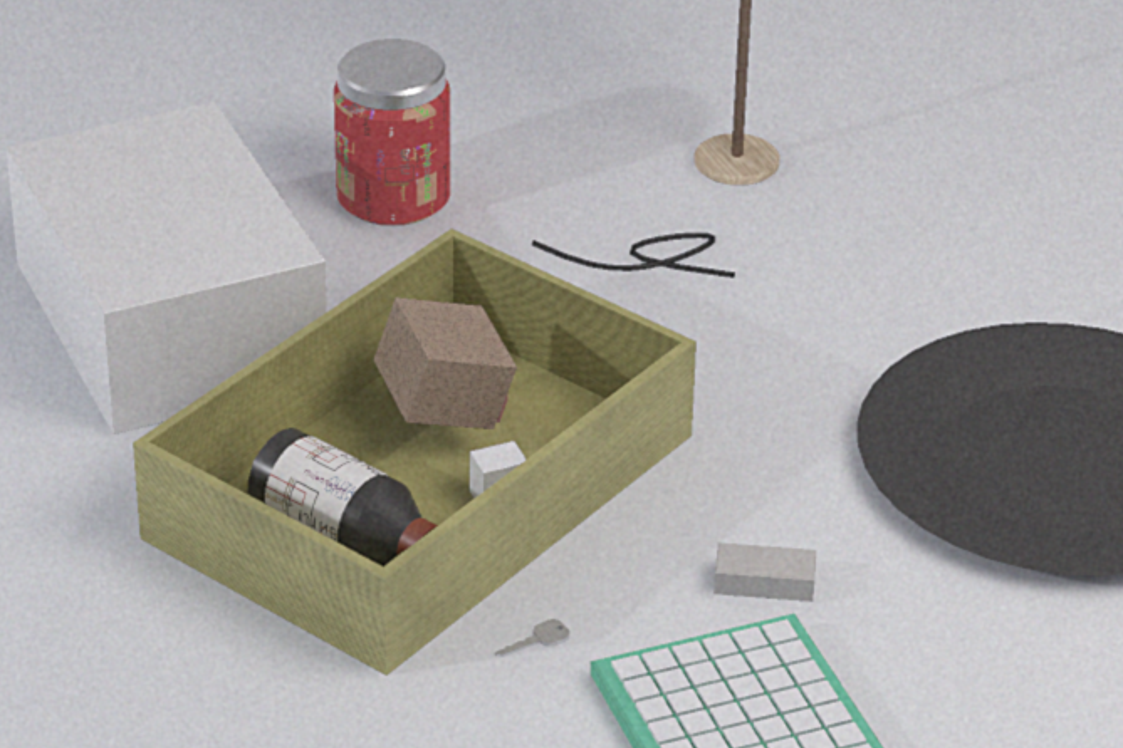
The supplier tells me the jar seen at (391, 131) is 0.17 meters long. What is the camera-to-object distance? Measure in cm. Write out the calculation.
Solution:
Physical size ≈ 17.0 cm (given)
Edge pixels: (392, 39), (392, 225)
Apparent size = 225 - 39 = 186 px
Focal length ≈ 3370 px
Depth = focal length * physical size / apparent size = 3370 * 17.0 / 186 = 308.0 cm
